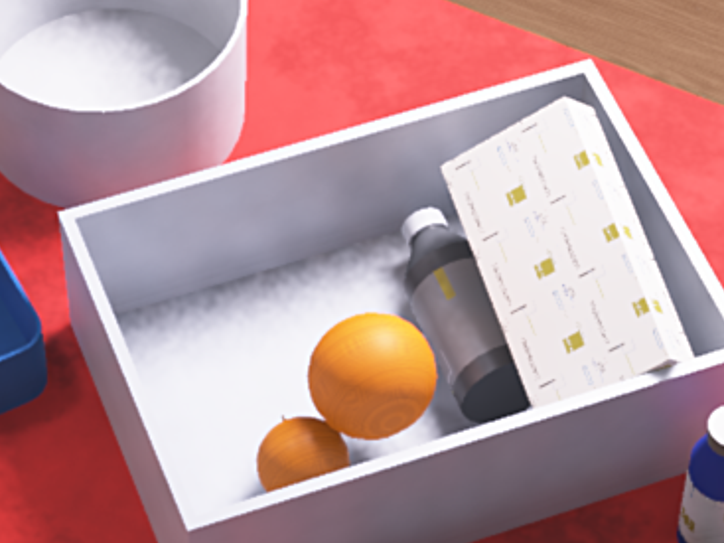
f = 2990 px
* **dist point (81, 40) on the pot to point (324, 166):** 0.28 metres
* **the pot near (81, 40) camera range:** 2.2 metres
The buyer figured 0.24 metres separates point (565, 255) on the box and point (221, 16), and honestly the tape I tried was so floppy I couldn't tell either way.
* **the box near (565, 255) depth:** 1.92 metres
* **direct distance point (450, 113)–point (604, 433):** 0.25 metres
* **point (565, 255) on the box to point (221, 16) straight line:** 0.38 metres
